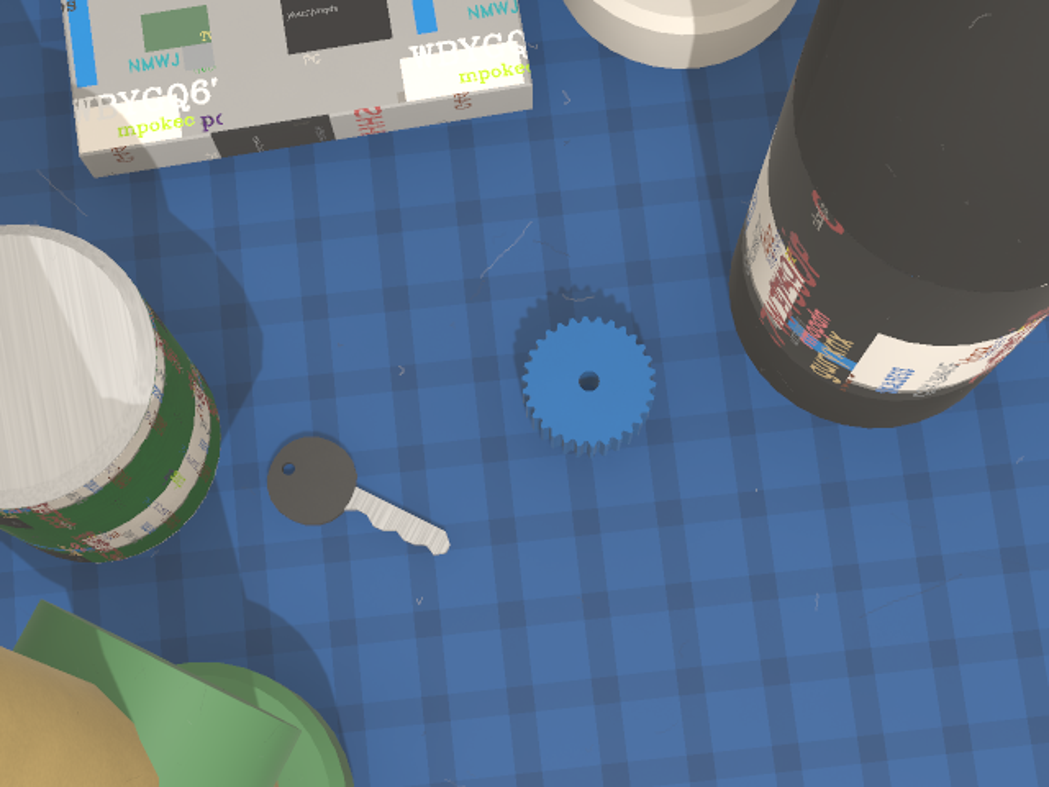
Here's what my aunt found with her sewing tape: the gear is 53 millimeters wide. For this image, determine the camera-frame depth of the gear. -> about 778 millimeters
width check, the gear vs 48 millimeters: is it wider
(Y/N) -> Y
